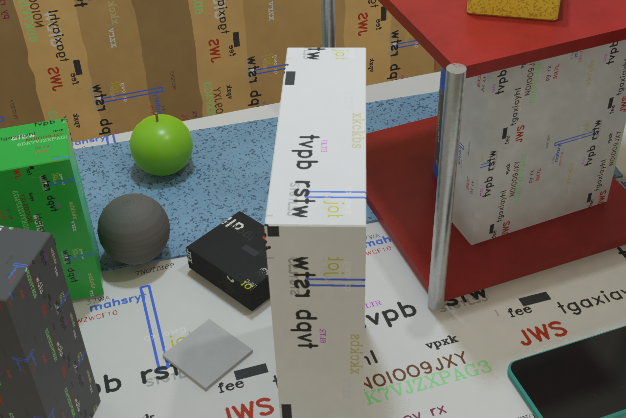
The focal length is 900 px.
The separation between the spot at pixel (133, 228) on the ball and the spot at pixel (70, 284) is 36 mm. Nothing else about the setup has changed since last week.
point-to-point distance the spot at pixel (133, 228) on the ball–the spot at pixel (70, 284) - 36 mm
